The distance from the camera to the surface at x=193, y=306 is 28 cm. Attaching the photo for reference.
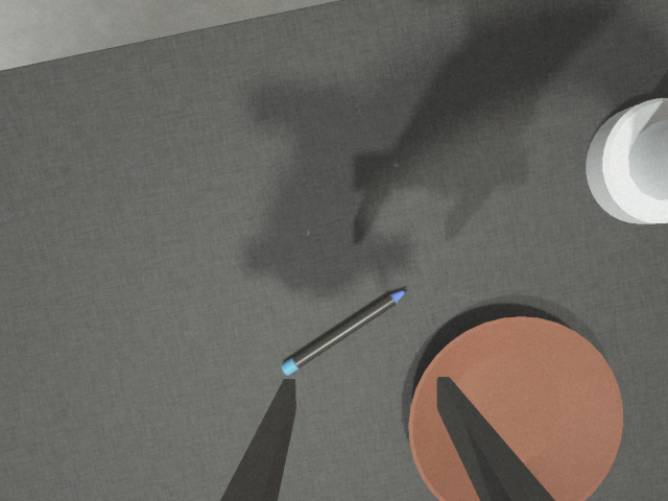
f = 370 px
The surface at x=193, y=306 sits 28 cm from the camera.
